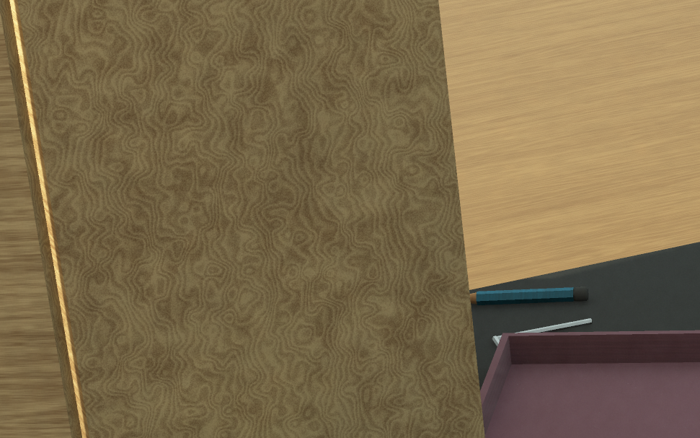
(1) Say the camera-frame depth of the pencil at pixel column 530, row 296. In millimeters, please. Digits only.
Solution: 1695
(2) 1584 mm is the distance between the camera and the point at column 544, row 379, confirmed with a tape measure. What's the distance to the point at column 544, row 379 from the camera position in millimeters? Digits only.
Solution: 1584
